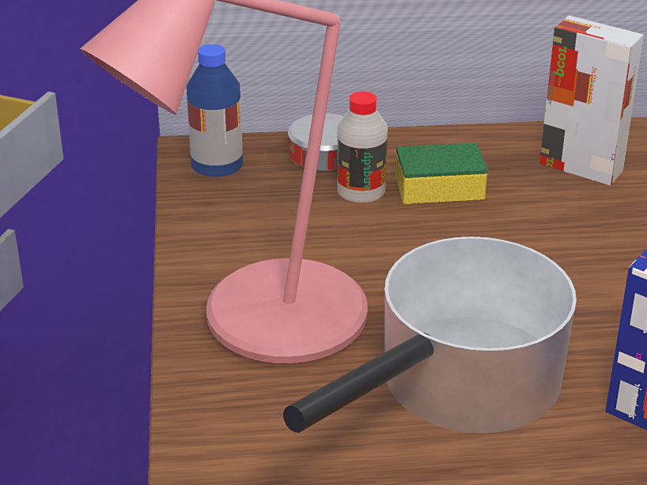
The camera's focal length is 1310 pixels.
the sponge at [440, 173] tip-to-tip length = 0.1 m
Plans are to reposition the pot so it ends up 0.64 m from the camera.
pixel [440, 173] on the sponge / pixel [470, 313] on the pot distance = 0.22 m
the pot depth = 1.28 m
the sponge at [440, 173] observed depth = 1.43 m
